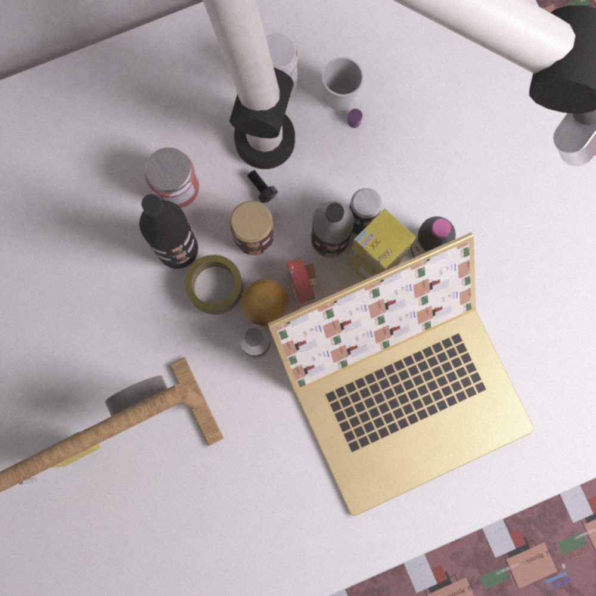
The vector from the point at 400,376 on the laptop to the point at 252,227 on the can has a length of 371 millimeters.
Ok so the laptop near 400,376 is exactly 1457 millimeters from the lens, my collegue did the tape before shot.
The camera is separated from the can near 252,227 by 1404 millimeters.
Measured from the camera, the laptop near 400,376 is 1457 millimeters away.
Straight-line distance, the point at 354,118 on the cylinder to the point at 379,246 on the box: 308 millimeters.
